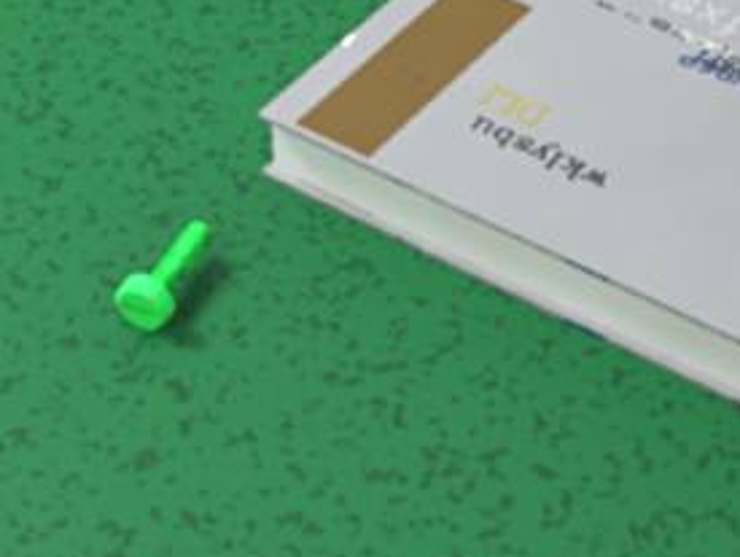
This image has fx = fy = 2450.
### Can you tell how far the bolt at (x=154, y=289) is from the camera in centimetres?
41.8cm.

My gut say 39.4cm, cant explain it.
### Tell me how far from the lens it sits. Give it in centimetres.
41.8cm.

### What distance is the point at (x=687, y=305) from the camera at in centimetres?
40.4cm.

